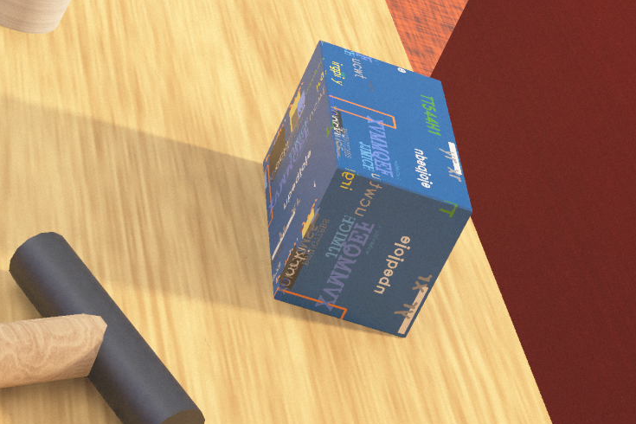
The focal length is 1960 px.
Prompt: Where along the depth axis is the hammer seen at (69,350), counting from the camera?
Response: 762mm

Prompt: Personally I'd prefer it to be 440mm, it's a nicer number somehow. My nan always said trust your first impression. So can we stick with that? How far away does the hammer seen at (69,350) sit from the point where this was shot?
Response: 762mm

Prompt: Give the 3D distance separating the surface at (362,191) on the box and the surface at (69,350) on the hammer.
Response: 165mm

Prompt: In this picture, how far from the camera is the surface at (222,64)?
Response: 1061mm

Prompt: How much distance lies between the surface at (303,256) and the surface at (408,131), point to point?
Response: 81mm

